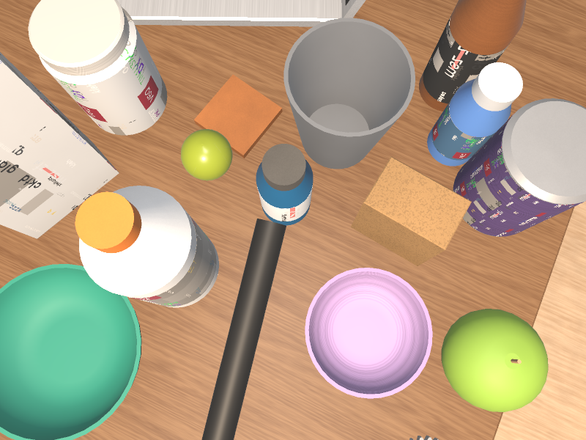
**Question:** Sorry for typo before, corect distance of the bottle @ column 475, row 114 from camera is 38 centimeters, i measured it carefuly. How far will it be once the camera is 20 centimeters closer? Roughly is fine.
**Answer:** 18 centimeters

